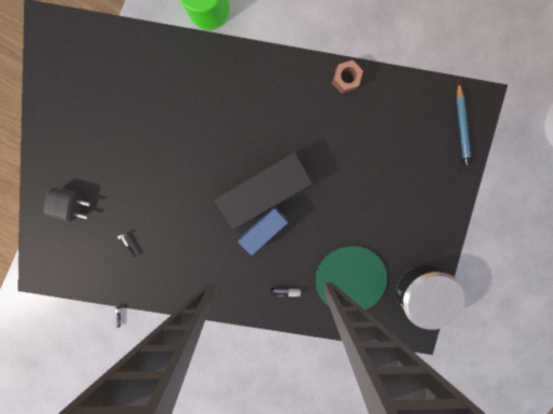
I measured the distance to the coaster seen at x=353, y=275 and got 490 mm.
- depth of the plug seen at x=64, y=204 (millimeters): 446
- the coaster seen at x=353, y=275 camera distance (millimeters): 490
